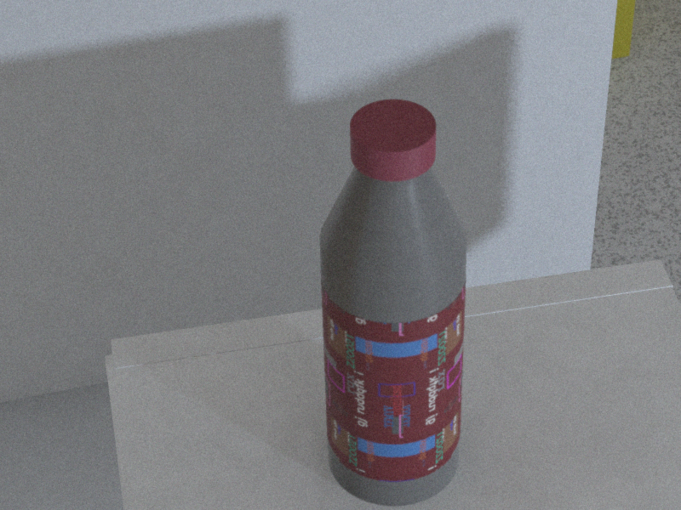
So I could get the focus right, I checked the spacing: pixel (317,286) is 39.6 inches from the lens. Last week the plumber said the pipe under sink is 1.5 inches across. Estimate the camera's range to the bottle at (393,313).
roughly 21.9 inches

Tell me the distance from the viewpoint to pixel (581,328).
roughly 26.9 inches

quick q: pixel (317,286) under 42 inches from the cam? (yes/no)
yes

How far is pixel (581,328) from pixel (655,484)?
roughly 3.2 inches

